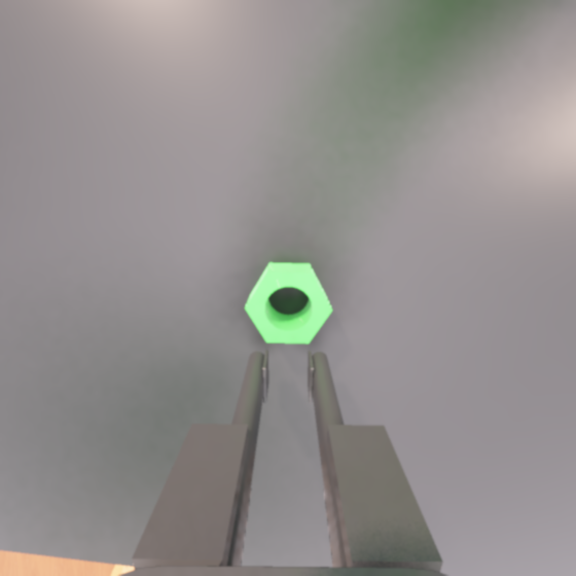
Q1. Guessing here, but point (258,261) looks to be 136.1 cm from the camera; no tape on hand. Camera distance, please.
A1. Approximately 14.6 cm.

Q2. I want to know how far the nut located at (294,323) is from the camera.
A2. Approximately 14.4 cm.

